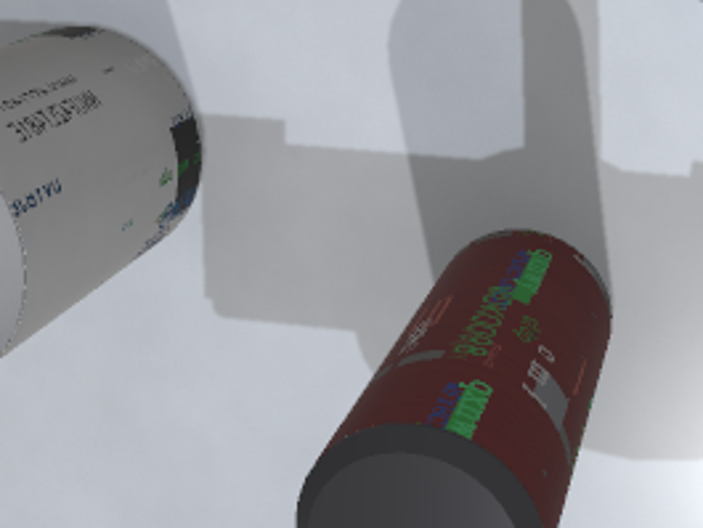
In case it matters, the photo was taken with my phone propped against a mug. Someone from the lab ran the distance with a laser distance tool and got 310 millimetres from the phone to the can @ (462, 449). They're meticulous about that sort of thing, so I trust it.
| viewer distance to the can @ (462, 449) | 310 millimetres |
